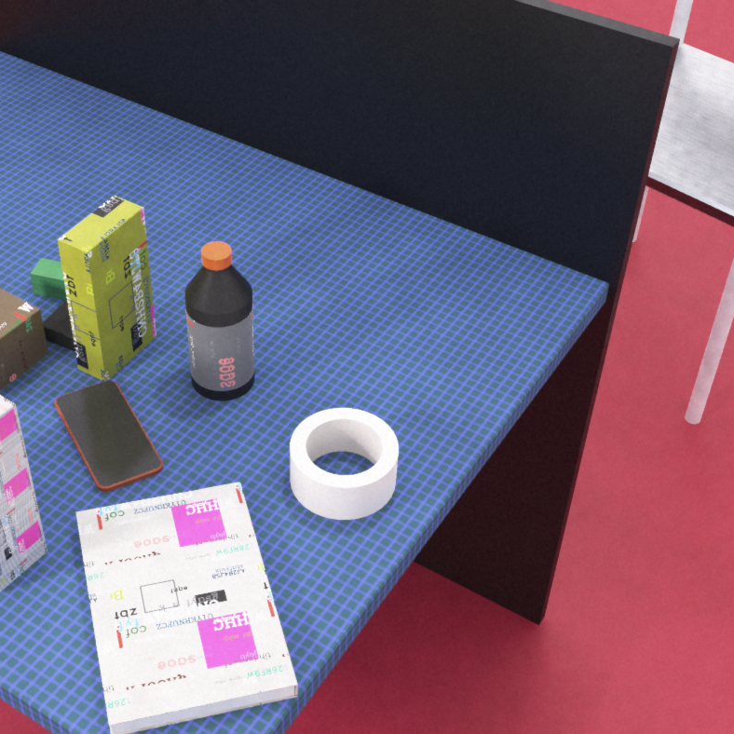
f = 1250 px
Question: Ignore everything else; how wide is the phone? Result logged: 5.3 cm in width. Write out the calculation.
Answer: Real span = 5.3 cm (your figure)
There's nothing to calculate: the width is 5.3 cm.
